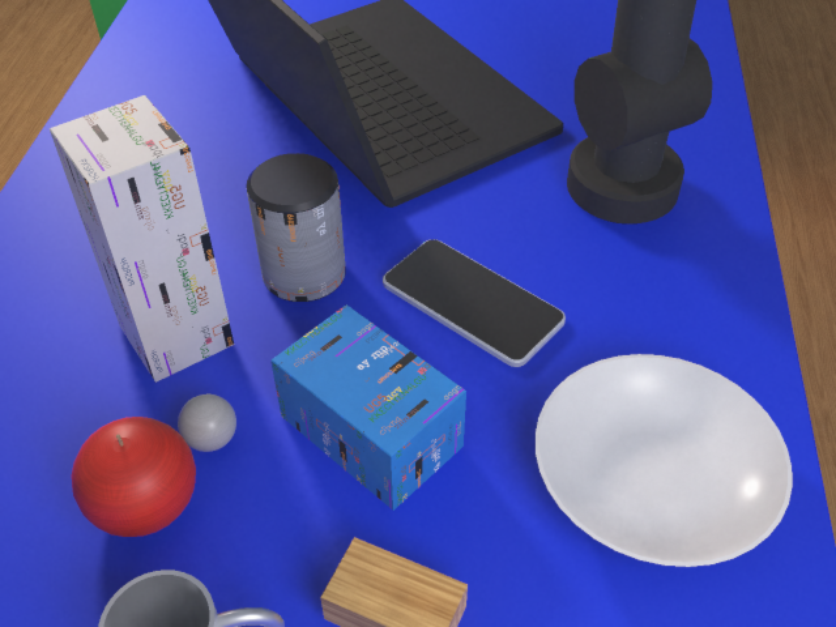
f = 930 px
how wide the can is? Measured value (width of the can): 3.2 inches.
3.2 inches
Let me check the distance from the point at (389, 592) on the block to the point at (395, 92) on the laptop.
26.2 inches
